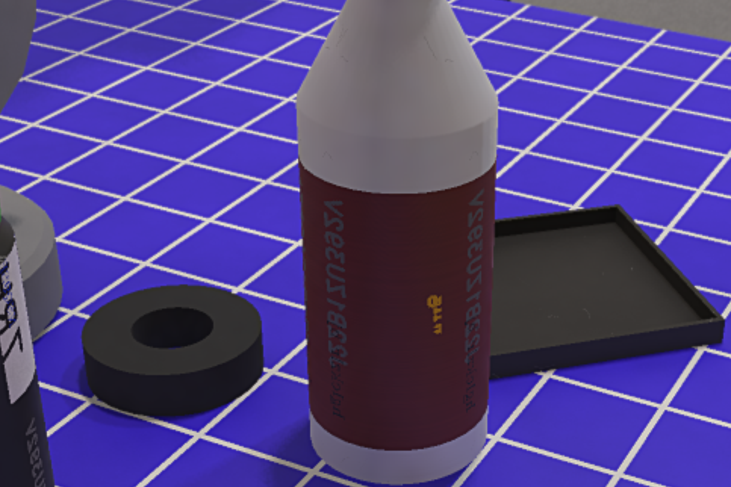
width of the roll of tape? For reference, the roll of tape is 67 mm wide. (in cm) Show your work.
Real size ≈ 6.7 cm (your figure)
Answer: 6.7 cm
